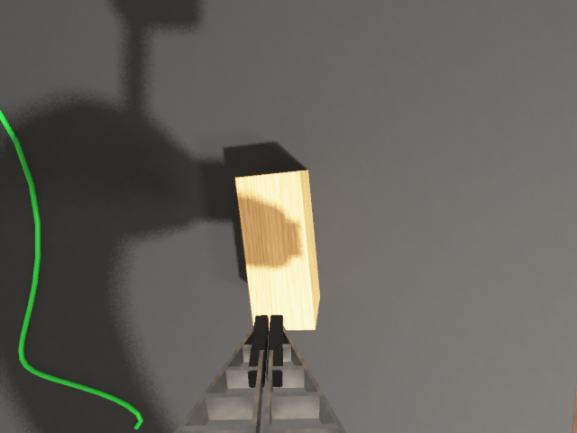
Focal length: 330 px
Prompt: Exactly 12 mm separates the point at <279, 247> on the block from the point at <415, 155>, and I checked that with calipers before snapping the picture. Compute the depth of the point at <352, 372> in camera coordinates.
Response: 28 cm

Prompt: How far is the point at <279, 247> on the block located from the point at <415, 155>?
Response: 12 mm can't be right. It looks like about 12 cm.

